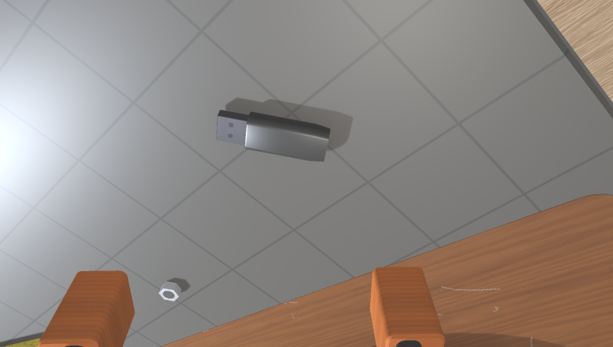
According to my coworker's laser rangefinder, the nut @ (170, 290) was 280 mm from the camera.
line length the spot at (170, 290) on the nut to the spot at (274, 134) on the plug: 122 mm
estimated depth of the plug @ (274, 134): 206 mm
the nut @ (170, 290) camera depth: 280 mm
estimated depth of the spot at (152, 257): 273 mm
